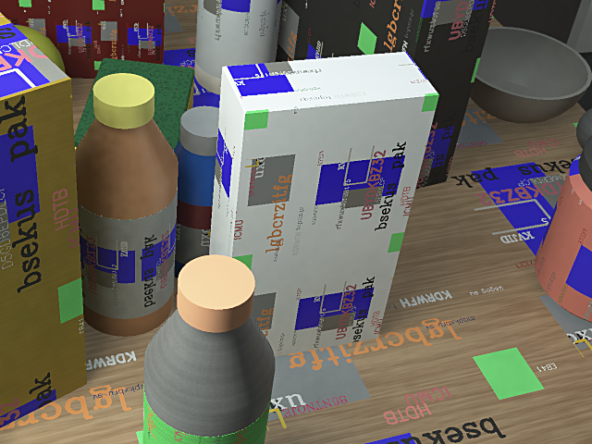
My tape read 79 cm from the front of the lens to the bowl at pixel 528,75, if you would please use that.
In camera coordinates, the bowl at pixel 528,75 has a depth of 79 cm.
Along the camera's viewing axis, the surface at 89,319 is 54 cm out.
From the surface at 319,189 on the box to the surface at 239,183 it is 4 cm.
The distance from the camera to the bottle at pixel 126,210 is 48 cm.
